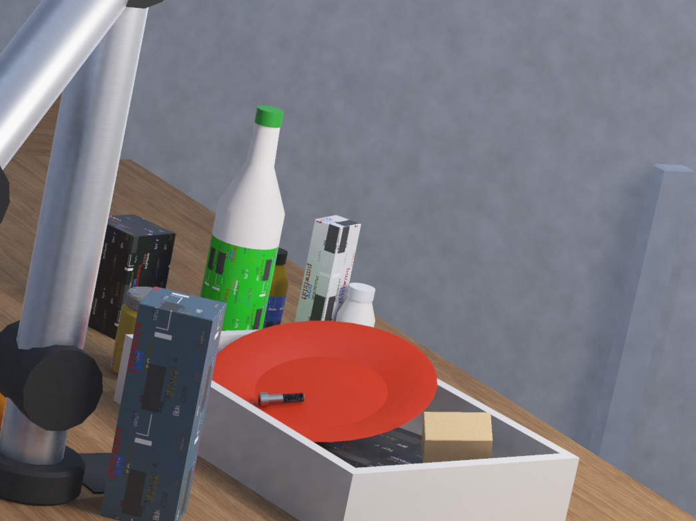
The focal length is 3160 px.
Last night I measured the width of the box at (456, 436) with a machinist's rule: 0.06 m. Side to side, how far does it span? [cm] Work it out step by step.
Real size ~ 6.0 cm (from the question)
So the width is 6.0 cm.
